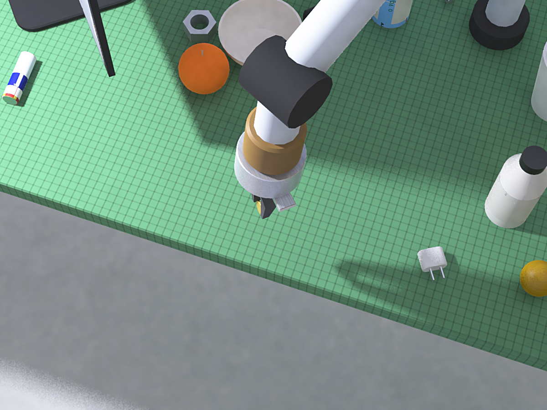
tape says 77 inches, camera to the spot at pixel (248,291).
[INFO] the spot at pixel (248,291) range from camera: 77 inches.
